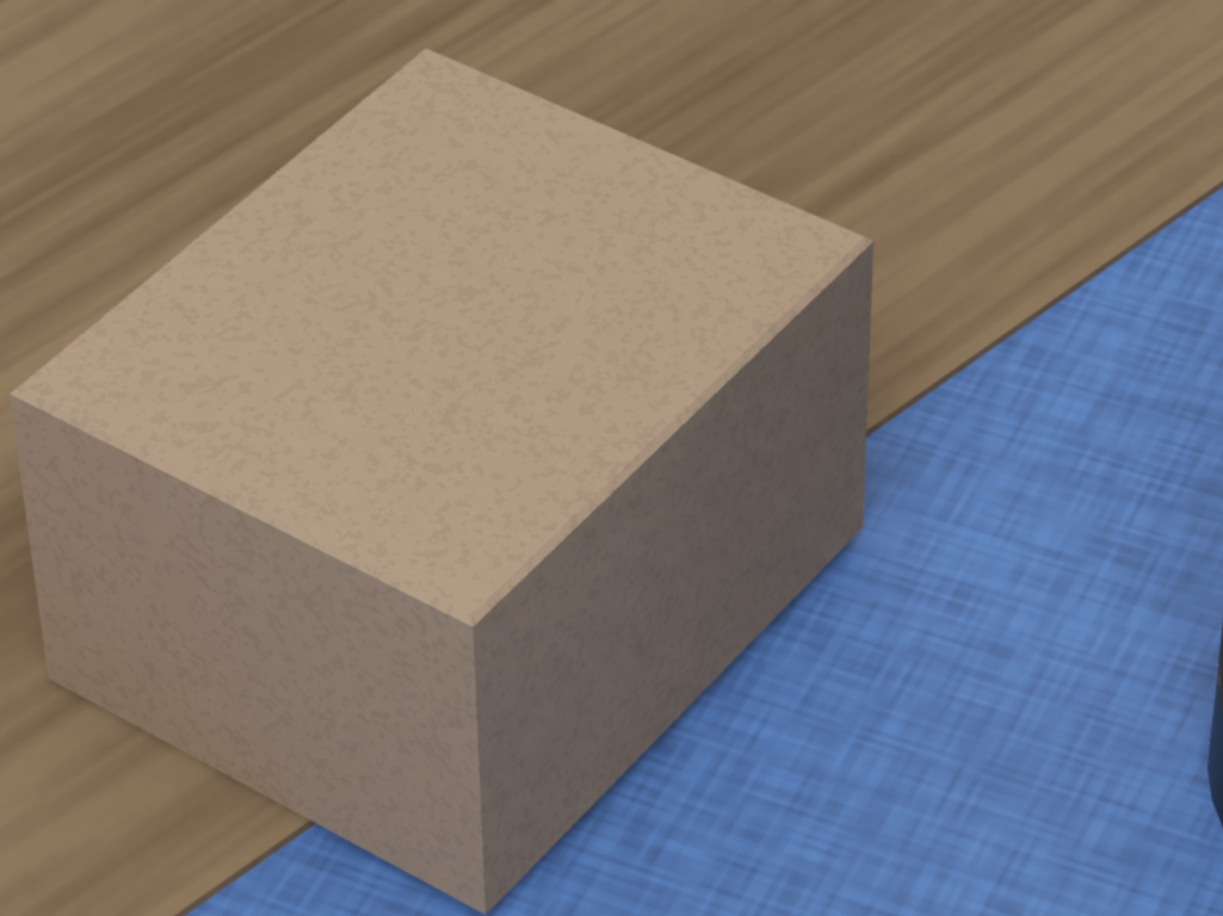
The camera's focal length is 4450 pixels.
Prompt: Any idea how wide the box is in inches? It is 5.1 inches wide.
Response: 5.1 inches.

